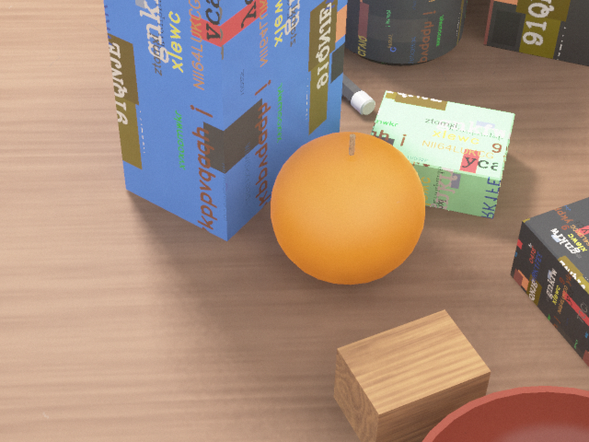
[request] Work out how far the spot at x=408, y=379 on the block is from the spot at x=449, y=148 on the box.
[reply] 14.9 cm
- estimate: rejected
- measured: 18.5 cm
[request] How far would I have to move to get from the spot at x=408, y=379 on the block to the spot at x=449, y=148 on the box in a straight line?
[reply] 18.5 cm
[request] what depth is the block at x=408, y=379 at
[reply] 53.8 cm
